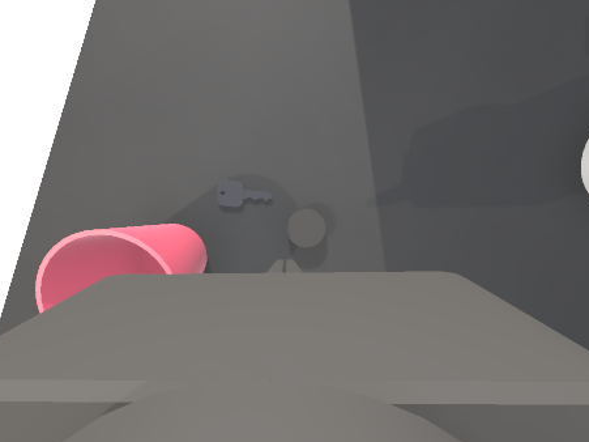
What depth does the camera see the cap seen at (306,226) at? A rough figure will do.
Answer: around 23 centimeters
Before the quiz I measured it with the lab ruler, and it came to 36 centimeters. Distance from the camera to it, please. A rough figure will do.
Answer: 36 centimeters
